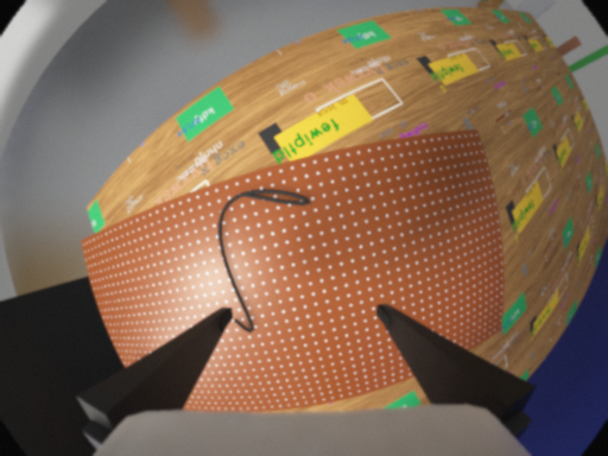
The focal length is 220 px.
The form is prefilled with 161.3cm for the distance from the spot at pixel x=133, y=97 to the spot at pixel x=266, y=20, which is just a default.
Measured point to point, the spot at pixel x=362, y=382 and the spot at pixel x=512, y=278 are 24.3cm apart.
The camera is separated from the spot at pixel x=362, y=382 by 21cm.
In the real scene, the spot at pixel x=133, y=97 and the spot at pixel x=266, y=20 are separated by 111.4cm, point to point.
